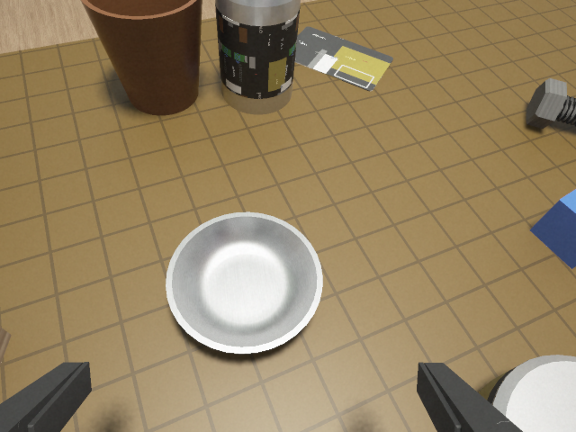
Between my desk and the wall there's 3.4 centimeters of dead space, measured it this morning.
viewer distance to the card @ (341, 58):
36.5 centimeters
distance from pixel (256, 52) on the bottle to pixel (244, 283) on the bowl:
14.9 centimeters
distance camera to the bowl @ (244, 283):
23.5 centimeters
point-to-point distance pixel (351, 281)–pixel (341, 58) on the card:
21 centimeters
